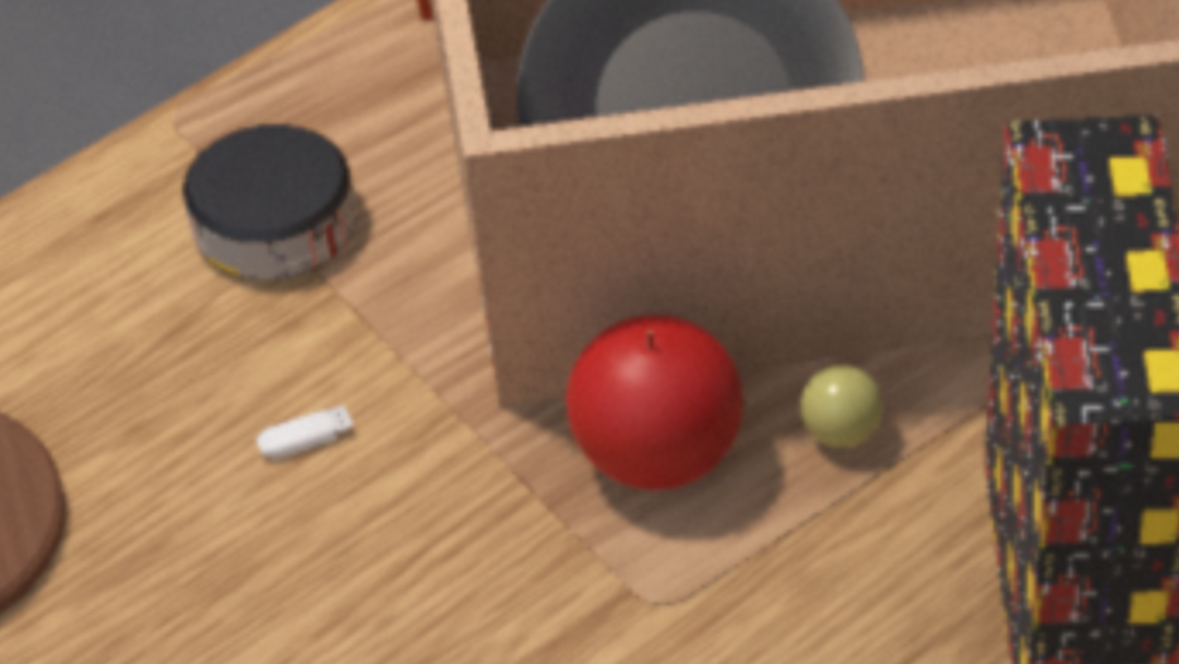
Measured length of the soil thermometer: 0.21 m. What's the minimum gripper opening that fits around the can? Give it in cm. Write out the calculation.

Distance ≈ 148.5 cm
Endpoints: (183, 201), (355, 201)
Apparent span = 355 − 183 = 172 px
Focal length ≈ 2930 px
Actual span = distance × apparent span ÷ focal length = 148.5 × 172 ÷ 2930 = 8.7 cm
